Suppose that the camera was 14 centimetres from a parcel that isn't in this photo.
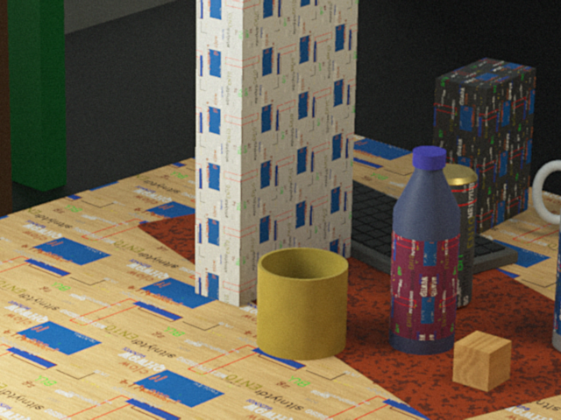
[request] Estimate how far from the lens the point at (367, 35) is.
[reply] Estimated at 564 centimetres.
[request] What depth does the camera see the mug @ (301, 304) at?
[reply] It's 205 centimetres away.
